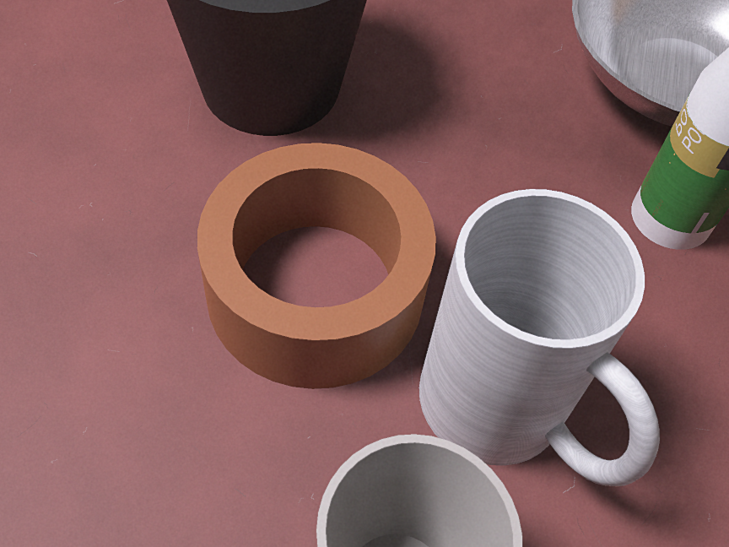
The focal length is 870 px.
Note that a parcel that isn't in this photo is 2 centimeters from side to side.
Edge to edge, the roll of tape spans 10 centimeters.
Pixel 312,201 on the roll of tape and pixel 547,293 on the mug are 13 centimeters apart.
